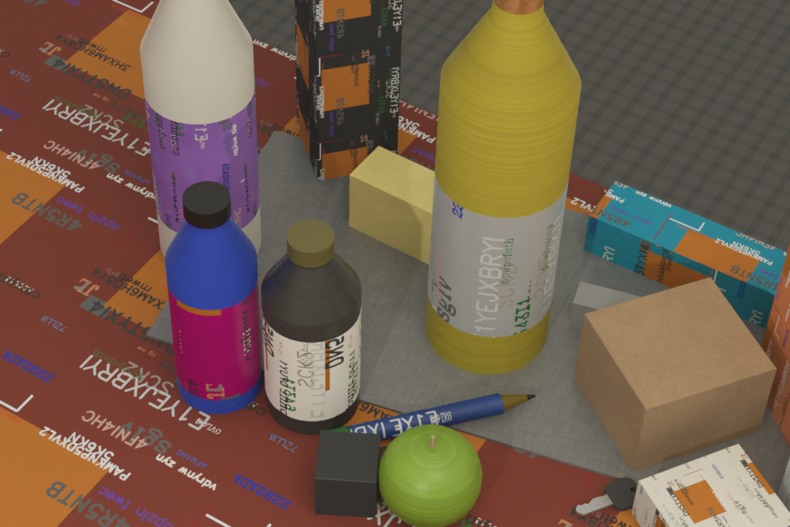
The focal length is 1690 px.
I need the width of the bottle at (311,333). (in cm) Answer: 6.4 cm
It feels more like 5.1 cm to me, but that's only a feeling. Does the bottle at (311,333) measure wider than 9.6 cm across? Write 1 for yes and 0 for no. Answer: 0
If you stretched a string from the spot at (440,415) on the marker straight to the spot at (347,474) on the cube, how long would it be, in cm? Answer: 9.5 cm
